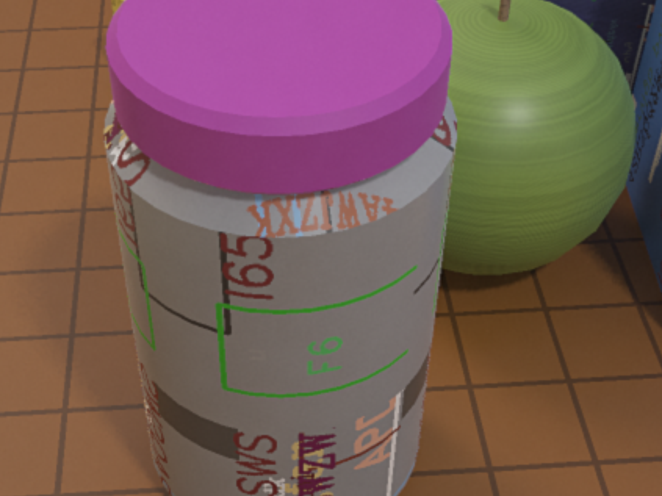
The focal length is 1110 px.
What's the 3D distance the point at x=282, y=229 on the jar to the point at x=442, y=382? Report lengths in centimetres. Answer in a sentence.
The 3D distance between the point at x=282, y=229 on the jar and the point at x=442, y=382 comes to 11.5 cm.
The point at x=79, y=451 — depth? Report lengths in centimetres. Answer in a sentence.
Along the camera's viewing axis, the point at x=79, y=451 is 26 cm out.
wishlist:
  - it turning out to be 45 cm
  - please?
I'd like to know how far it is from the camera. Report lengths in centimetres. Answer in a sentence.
The depth of the point at x=79, y=451 is 26 cm.
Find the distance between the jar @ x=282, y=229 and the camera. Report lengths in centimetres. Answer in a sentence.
Along the camera's viewing axis, the jar @ x=282, y=229 is 17.6 cm out.
